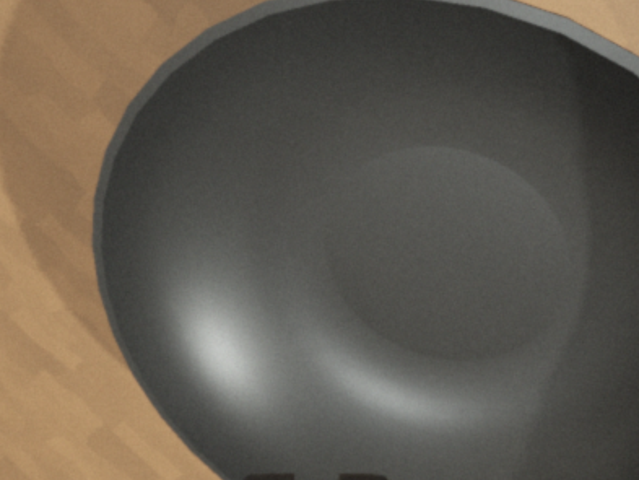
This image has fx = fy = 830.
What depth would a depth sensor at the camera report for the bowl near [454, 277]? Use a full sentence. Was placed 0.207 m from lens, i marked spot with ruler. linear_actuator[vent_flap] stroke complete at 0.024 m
The z-distance from the camera to the bowl near [454, 277] is 0.207 m.

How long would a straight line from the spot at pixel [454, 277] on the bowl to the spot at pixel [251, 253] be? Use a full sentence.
Between the spot at pixel [454, 277] on the bowl and the spot at pixel [251, 253], the distance is 0.053 m.

